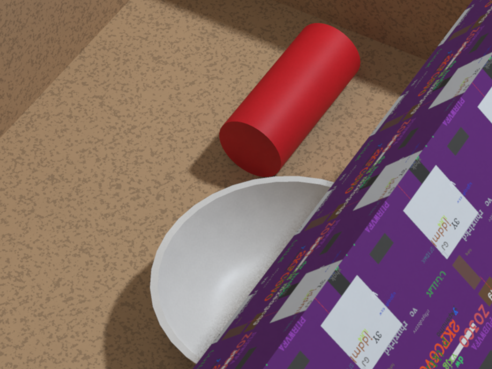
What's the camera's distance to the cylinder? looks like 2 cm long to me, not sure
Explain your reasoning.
Actual span: about 7.6 cm
Edge pixels: (237, 164), (342, 33)
Span in the image = sqrt((342 - 237)^2 + (164 - 33)^2) = 168 px
Focal length: about 1910 px
Distance = focal length * actual span / span in the image = 1910 * 7.6 / 168 = 86.4 cm
